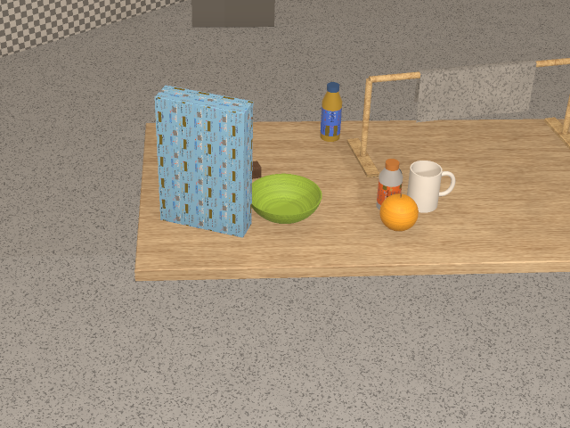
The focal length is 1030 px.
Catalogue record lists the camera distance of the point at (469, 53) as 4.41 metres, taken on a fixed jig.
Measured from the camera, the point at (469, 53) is 4.41 metres away.
